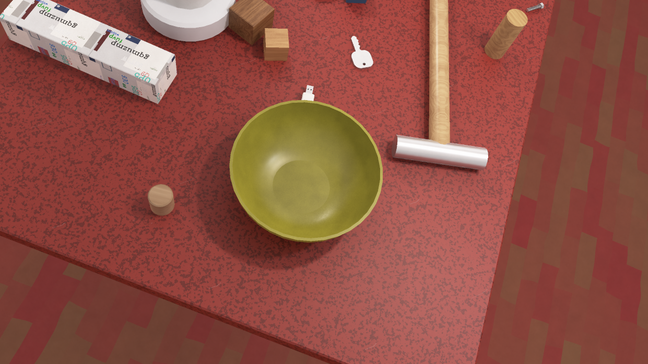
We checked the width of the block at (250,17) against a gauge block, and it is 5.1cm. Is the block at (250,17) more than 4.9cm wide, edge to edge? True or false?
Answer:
true
